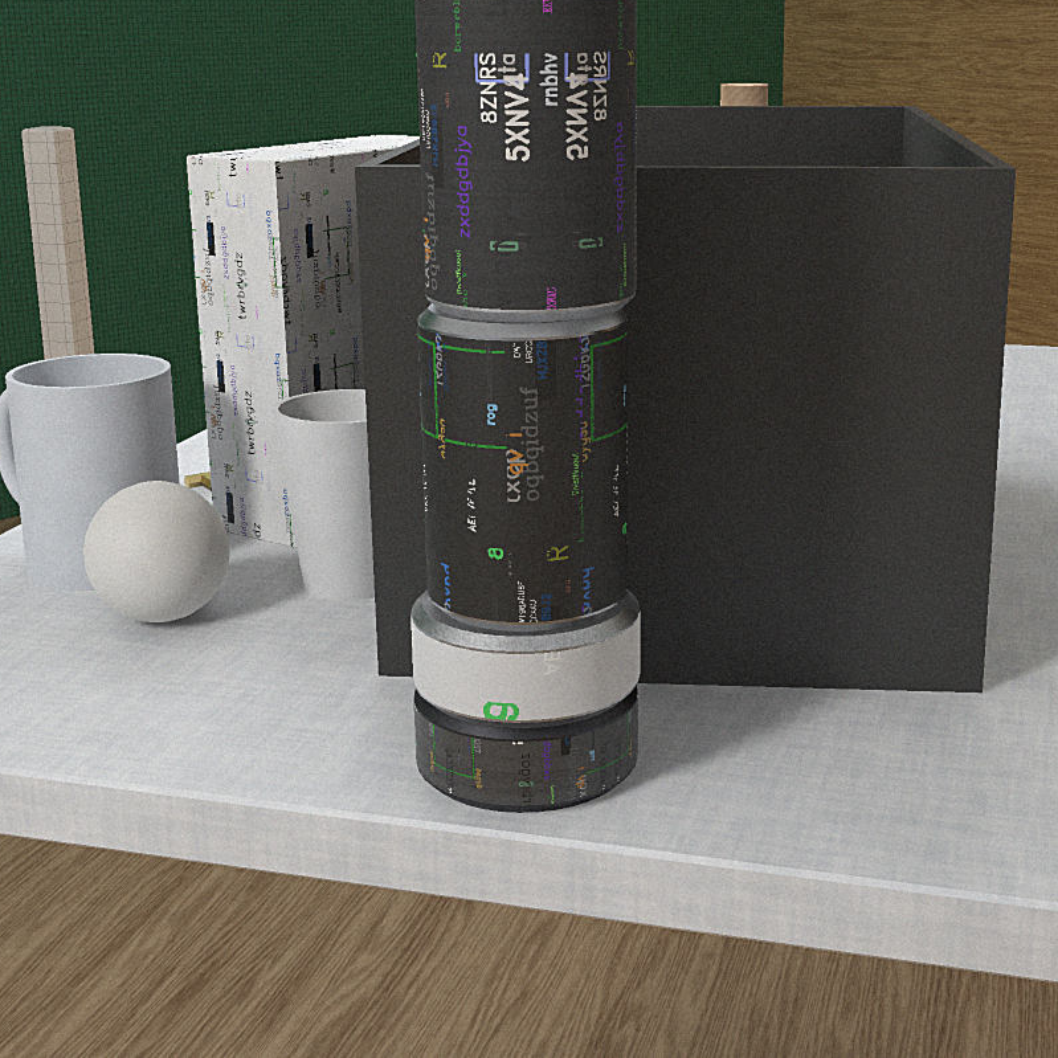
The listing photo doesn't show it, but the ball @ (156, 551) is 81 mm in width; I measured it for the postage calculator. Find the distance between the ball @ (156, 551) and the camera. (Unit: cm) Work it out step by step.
True size = 8.1 cm (your figure)
Endpoints: (105, 602), (207, 501)
Size in pixels = sqrt((207 - 105)^2 + (602 - 501)^2) = 144 px
Focal length: about 1620 px
Distance from the camera = focal length * true size / size in pixels = 1620 * 8.1 / 144 = 91.1 cm
